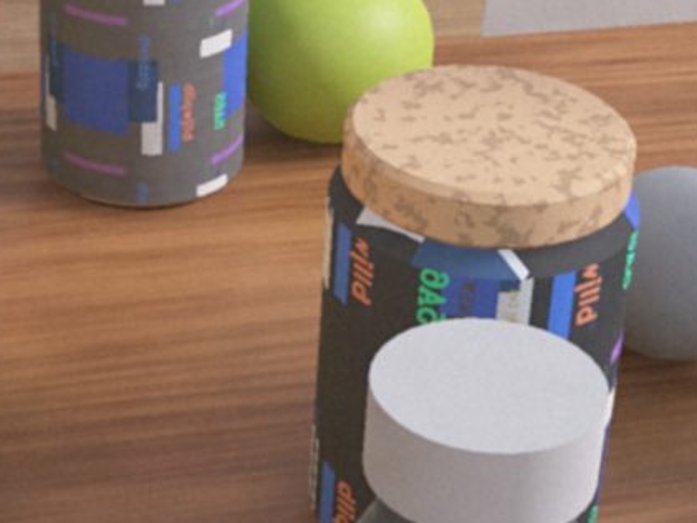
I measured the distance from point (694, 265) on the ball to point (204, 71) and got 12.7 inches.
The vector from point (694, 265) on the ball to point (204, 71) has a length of 12.7 inches.
